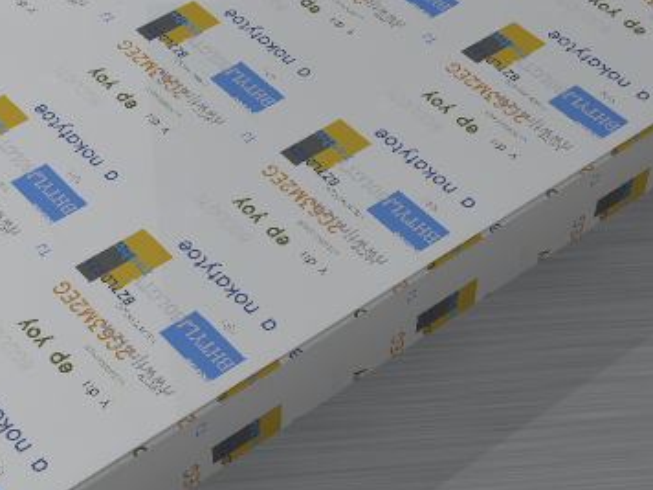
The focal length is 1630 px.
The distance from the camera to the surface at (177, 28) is 36.1 centimetres.
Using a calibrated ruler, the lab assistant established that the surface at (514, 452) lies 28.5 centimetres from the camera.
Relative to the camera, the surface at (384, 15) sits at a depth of 33.6 centimetres.
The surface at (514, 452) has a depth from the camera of 28.5 centimetres.
